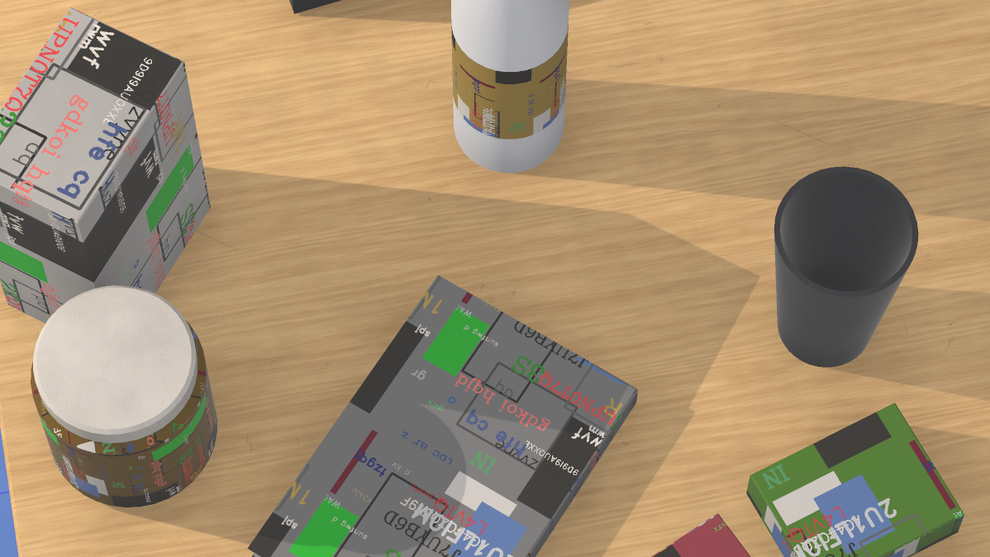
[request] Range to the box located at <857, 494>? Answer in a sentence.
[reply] The distance between the lens and the box located at <857, 494> is 1.63 m.
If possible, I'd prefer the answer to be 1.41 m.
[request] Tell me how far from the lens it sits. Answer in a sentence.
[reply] The z-distance from the camera to the box located at <857, 494> is 1.63 m.
